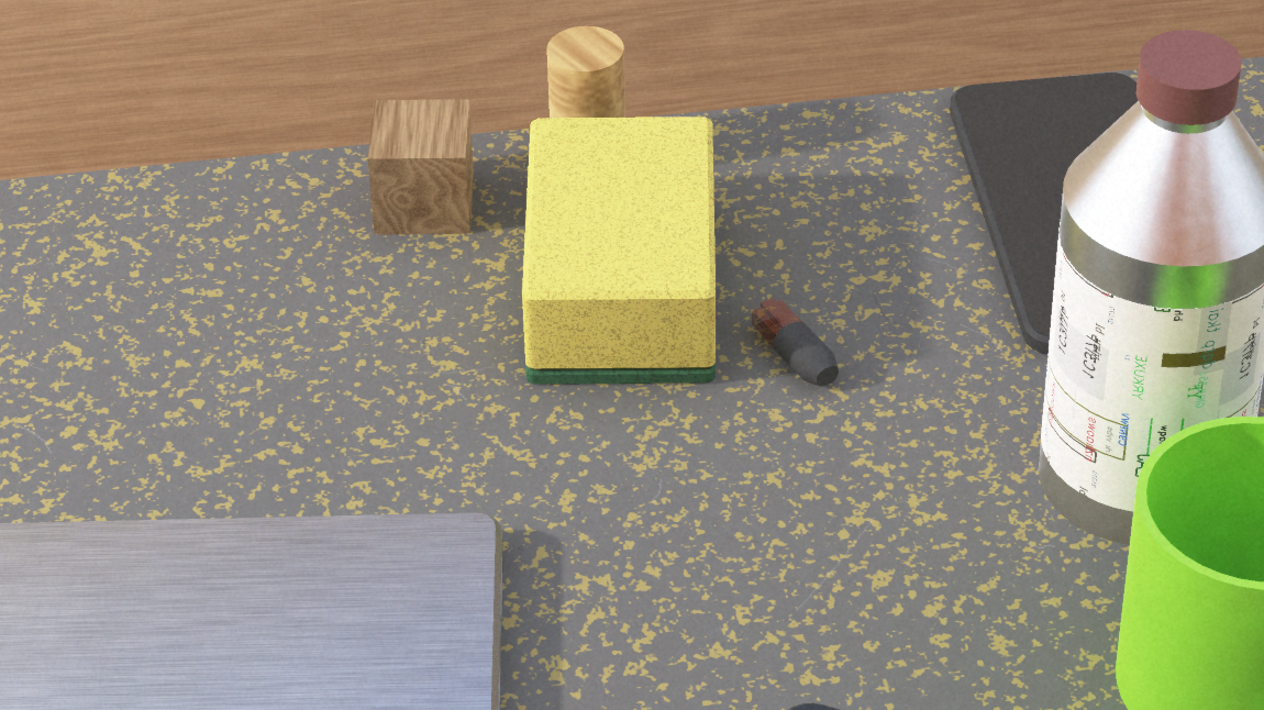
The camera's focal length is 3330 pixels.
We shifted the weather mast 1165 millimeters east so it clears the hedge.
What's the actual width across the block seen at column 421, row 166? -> around 37 millimeters
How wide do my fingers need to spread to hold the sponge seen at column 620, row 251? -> around 64 millimeters
